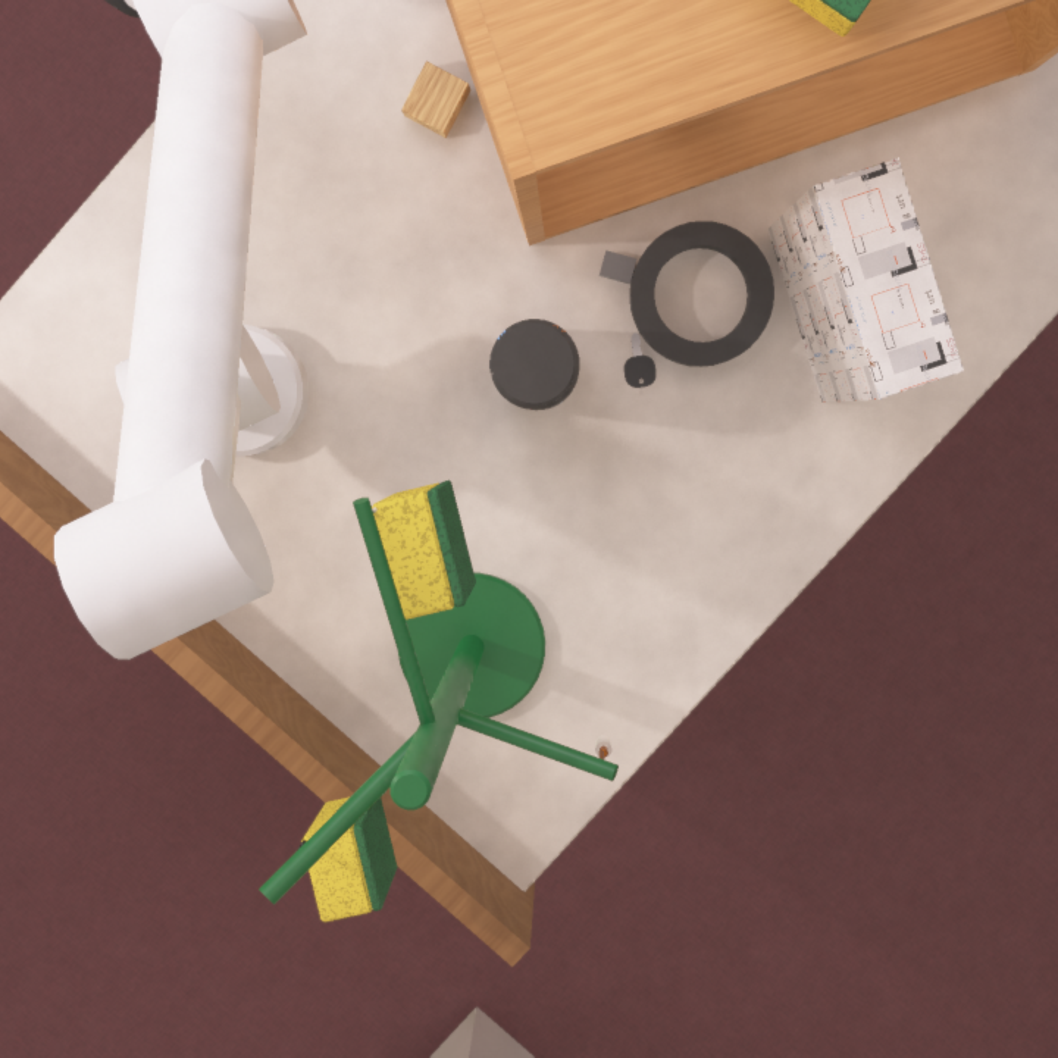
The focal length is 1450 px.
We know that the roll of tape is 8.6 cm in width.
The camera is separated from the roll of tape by 88.1 cm.
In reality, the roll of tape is 8.6 cm wide.
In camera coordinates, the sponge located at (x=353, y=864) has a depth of 72.3 cm.
